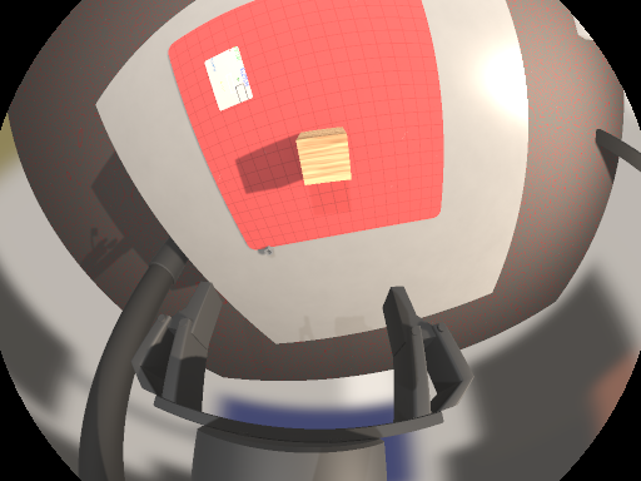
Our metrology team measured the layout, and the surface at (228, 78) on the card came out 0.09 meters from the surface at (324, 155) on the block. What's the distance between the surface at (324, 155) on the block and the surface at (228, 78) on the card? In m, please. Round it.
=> 0.09 meters
